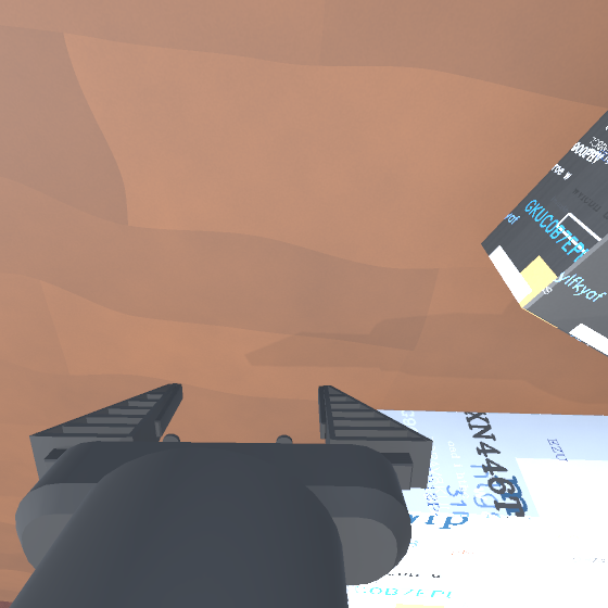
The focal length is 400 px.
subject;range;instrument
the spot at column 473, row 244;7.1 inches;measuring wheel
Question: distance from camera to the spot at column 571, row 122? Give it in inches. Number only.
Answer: 5.8

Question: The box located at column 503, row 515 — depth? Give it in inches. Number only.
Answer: 7.8

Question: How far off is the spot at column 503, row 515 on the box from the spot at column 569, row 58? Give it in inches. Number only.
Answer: 7.8

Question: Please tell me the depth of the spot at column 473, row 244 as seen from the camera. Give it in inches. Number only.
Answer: 7.1

